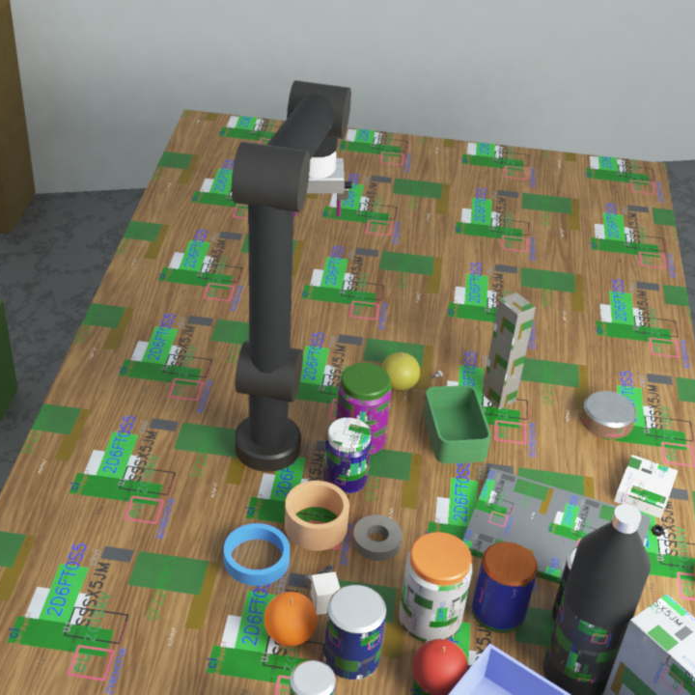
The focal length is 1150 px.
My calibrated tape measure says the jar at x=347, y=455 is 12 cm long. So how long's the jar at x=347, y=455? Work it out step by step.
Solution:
True span: about 12.0 cm (your figure)
No estimate is needed, so the answer is 12.0 cm.
